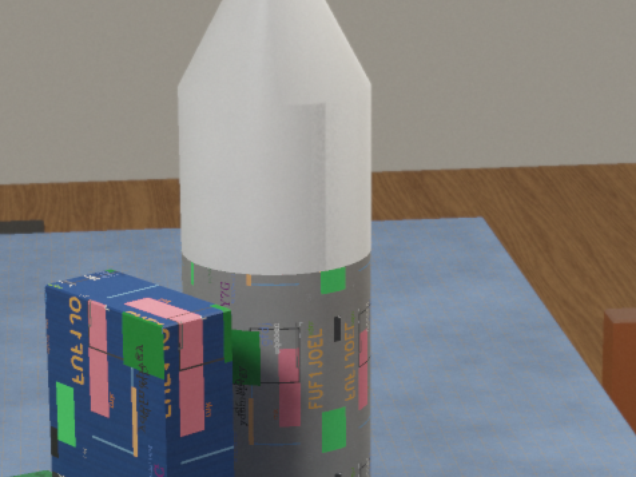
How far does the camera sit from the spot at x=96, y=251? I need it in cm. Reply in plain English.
The range from the camera to the spot at x=96, y=251 is 168.3 cm.
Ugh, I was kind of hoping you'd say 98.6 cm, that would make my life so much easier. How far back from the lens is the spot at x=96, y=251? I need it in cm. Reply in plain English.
Along the camera's viewing axis, the spot at x=96, y=251 is 168.3 cm out.
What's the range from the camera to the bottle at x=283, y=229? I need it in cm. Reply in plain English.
In camera coordinates, the bottle at x=283, y=229 has a depth of 106.6 cm.
